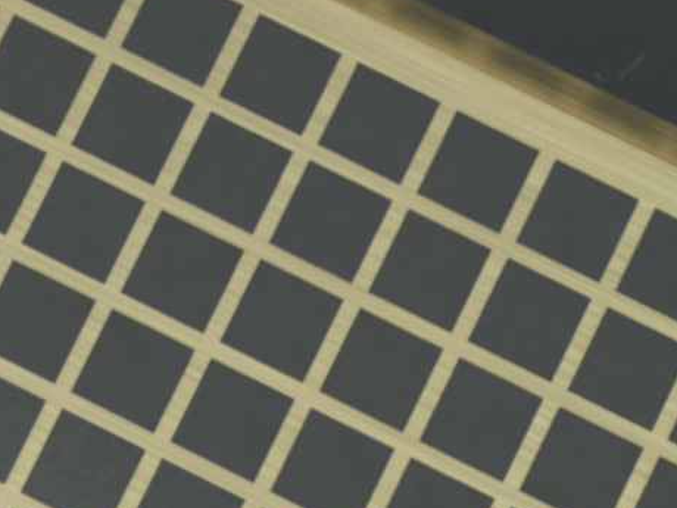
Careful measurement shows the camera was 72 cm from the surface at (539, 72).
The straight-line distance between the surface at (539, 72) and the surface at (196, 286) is 9 cm.
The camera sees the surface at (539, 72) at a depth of 72 cm.
